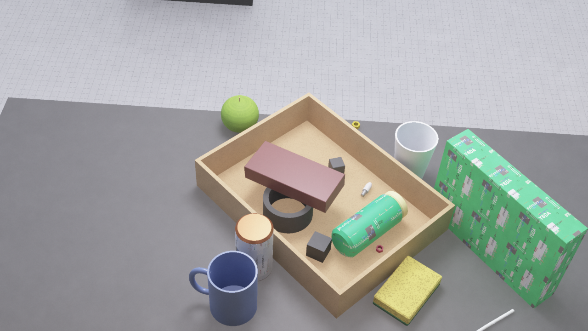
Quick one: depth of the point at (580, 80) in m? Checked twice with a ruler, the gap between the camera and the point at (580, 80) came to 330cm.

3.3 m.

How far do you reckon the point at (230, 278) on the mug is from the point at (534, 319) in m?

Around 0.63 m.

